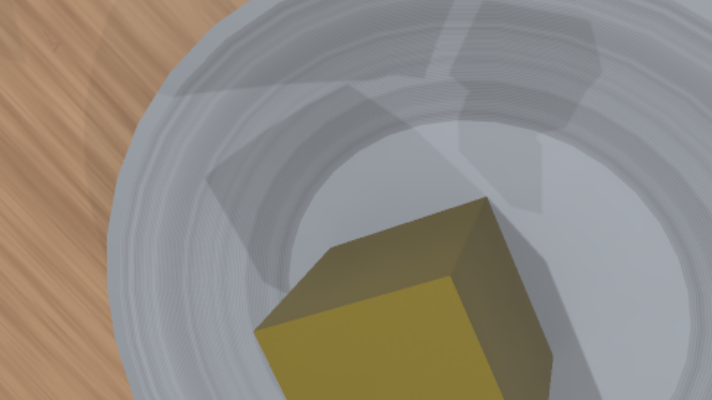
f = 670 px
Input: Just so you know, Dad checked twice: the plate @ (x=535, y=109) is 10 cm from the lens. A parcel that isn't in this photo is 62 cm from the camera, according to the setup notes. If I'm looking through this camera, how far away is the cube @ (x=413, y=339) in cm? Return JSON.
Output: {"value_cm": 8.7}
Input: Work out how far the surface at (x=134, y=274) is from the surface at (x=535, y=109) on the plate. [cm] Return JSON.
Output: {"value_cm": 7.3}
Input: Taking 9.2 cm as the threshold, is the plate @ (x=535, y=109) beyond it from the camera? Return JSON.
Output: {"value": true}
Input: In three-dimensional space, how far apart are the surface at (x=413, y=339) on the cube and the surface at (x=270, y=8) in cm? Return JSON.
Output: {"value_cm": 4.9}
